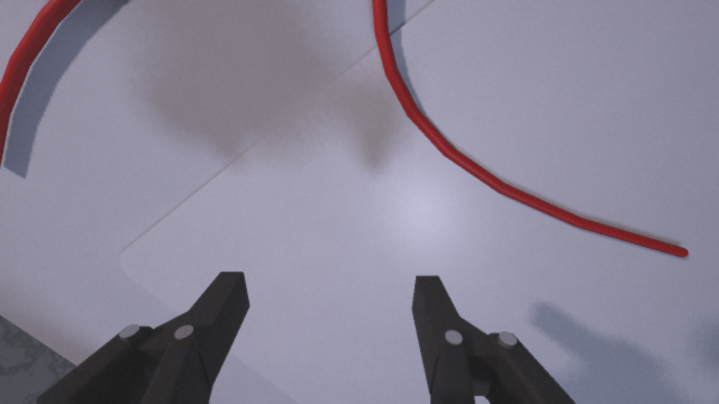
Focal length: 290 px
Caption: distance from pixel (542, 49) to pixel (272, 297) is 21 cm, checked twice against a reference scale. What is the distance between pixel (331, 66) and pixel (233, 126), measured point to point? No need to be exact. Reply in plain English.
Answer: A string stretched from pixel (331, 66) to pixel (233, 126) would measure 6 cm.
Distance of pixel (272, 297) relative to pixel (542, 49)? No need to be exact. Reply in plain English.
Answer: The straight-line distance between pixel (542, 49) and pixel (272, 297) is 21 cm.
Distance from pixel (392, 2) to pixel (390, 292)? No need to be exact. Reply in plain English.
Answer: Going straight from pixel (390, 292) to pixel (392, 2) covers 17 cm.
